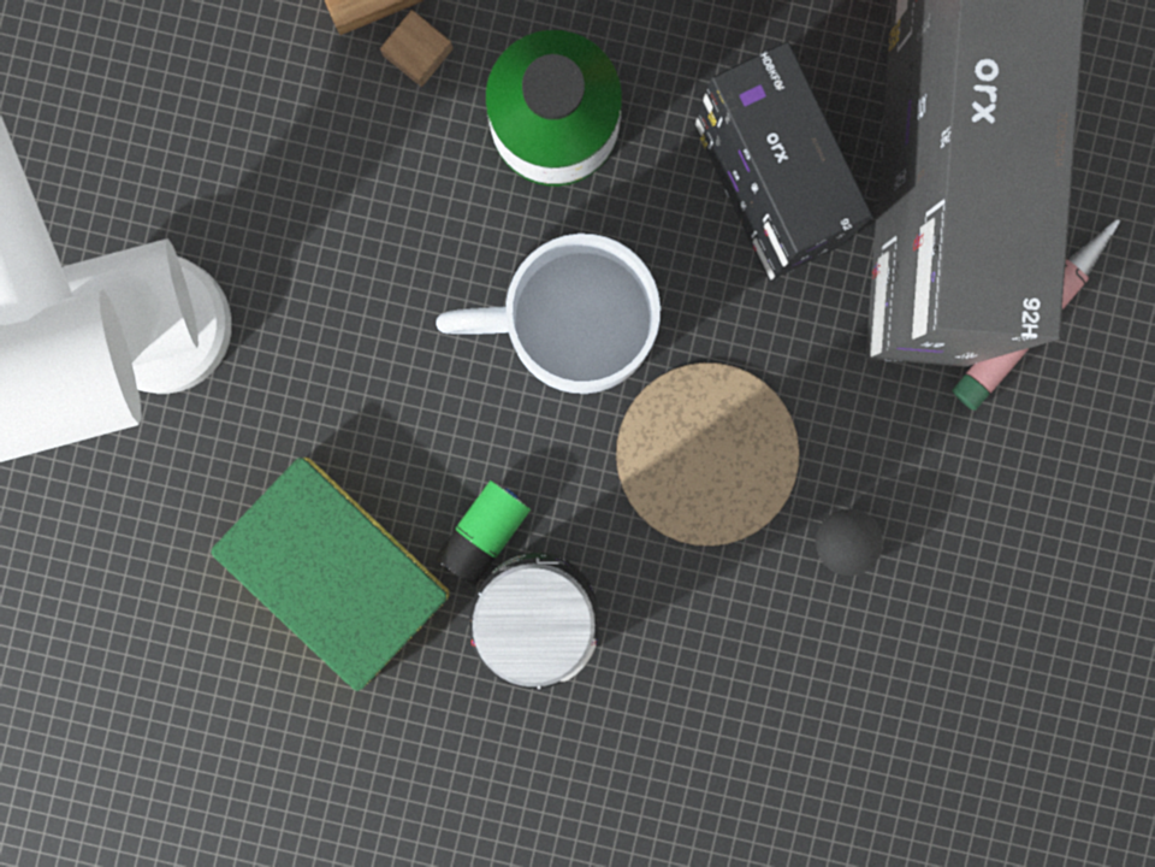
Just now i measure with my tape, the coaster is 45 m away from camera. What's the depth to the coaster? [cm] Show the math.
45 m can't be right, so I'll go by the picture.
Physical size ≈ 9.5 cm
Opposite edges: (617, 454), (798, 454)
Apparent size = 798 − 617 = 181 px
Focal length ≈ 2820 px
Depth = focal length × physical size / apparent size = 2820 × 9.5 / 181 = 148.0 cm
